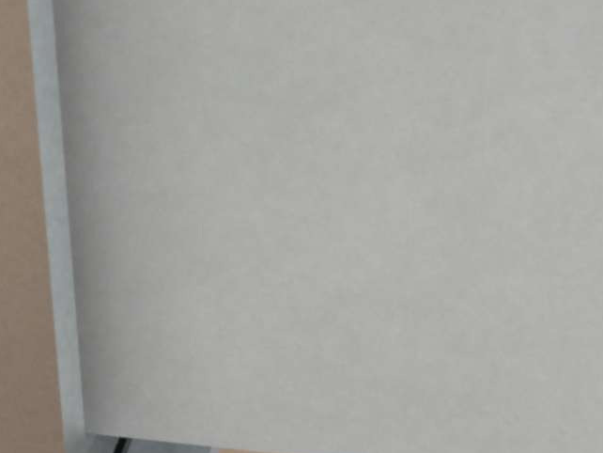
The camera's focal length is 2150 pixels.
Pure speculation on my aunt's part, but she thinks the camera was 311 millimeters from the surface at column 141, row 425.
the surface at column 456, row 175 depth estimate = 225 millimeters
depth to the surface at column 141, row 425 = 250 millimeters
